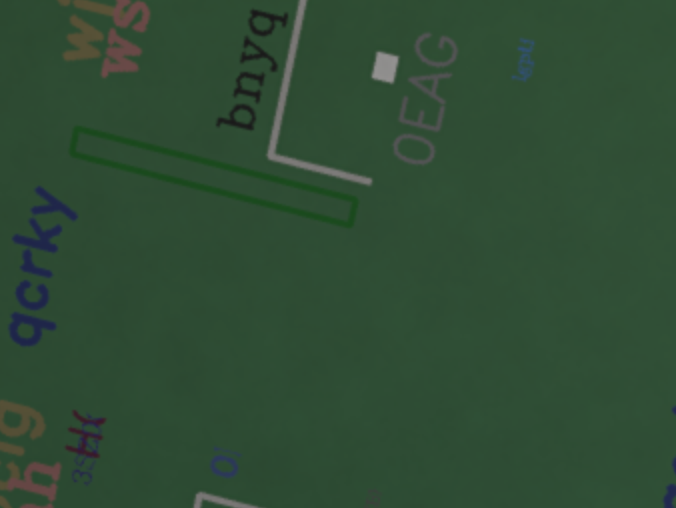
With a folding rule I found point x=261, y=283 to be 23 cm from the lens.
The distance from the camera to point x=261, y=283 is 23 cm.
